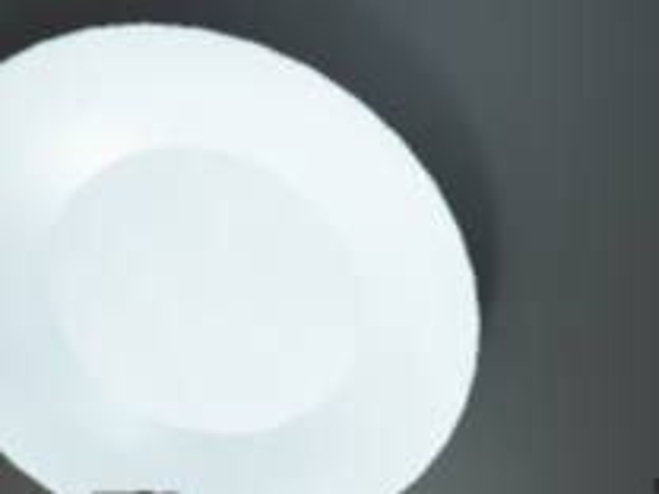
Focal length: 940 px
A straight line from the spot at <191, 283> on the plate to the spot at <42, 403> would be 9.1 cm long.
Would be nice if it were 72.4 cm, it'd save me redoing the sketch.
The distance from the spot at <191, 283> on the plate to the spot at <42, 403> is 9.1 cm.
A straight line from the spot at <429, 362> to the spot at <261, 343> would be 7.4 cm long.
